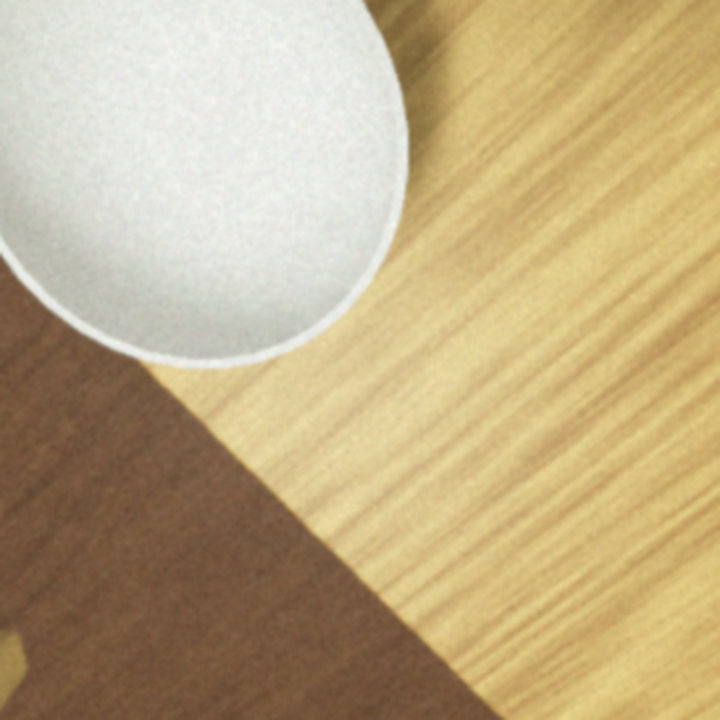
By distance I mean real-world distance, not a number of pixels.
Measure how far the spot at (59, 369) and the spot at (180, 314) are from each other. Approximately 1164 mm.
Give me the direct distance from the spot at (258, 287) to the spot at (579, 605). My estimate is 205 mm.
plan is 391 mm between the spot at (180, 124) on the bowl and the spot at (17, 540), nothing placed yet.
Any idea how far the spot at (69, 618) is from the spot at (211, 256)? My estimate is 1379 mm.
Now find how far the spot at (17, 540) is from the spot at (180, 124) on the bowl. I get 1346 mm.
